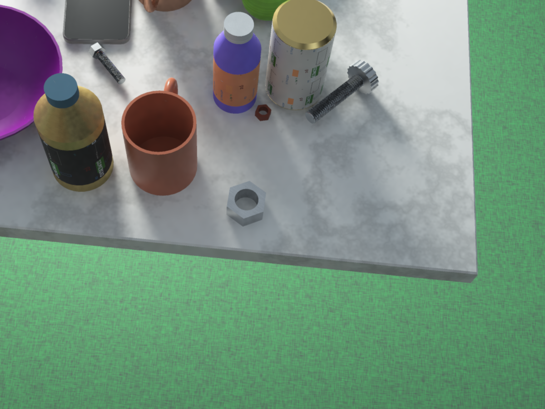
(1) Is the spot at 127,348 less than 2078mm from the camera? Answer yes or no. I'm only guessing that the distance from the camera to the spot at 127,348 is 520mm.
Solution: yes
